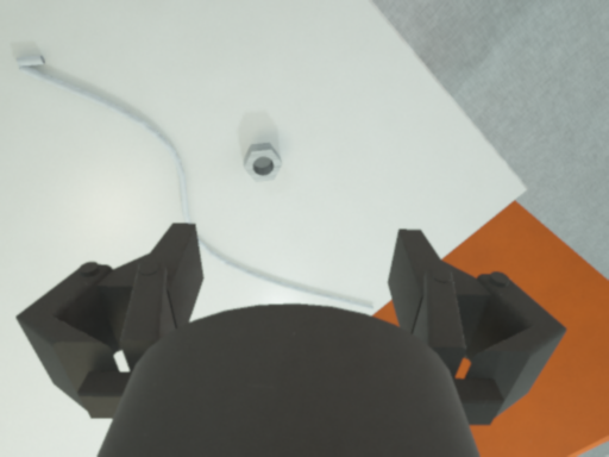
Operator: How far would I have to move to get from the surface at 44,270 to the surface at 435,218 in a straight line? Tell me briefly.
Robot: It comes to 358 mm.
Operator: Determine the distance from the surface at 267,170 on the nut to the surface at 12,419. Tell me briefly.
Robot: roughly 429 mm
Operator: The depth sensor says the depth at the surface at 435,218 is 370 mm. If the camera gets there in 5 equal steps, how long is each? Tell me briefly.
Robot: Going by the figure you gave, it's 74 mm.
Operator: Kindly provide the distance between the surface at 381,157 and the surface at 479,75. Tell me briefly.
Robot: I get 871 mm.
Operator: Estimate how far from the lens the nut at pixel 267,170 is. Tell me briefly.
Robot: It's 297 mm away.
